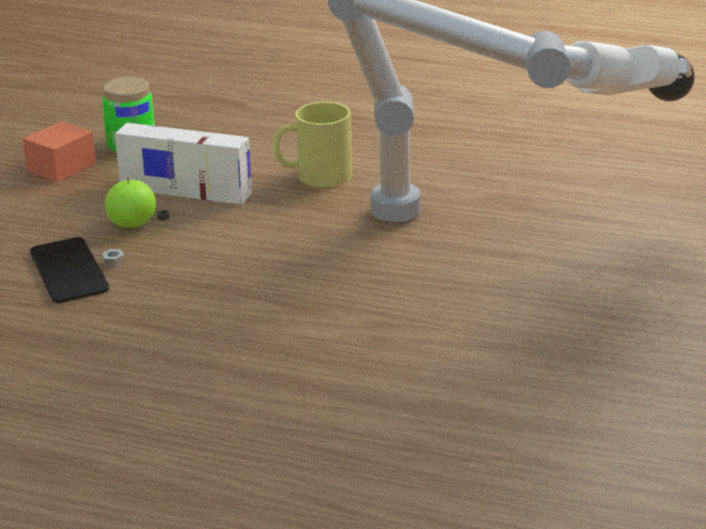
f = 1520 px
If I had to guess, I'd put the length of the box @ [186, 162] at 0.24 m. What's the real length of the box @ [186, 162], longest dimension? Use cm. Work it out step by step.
Distance from the camera: about 222.0 cm
Edge pixels: (117, 155), (250, 171)
Apparent size = sqrt((250 - 117)^2 + (171 - 155)^2) = 134 px
Actual size = distance from the camera * apparent size / focal length = 222.0 * 134 / 1520 = 19.6 cm
